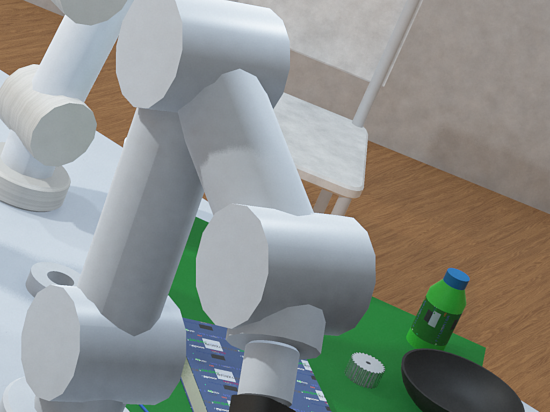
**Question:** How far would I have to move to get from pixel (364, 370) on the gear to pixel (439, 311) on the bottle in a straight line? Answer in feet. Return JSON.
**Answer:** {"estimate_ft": 0.6}

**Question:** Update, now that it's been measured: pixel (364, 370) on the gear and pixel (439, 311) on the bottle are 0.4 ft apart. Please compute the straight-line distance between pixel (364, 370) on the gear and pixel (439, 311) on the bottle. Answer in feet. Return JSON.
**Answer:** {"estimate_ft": 0.4}

